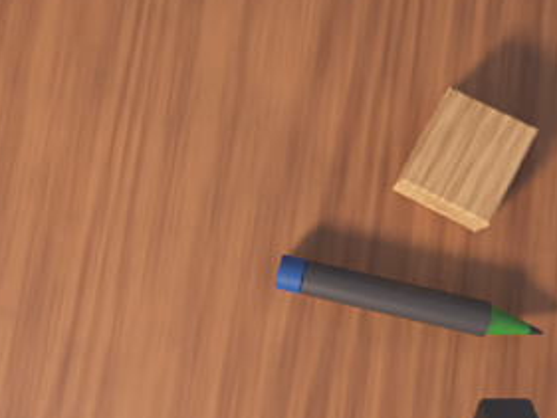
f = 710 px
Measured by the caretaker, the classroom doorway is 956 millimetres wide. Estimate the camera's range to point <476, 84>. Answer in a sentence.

The camera depth at point <476, 84> is 392 millimetres.

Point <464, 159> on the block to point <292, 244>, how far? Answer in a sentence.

Point <464, 159> on the block and point <292, 244> are 98 millimetres apart.

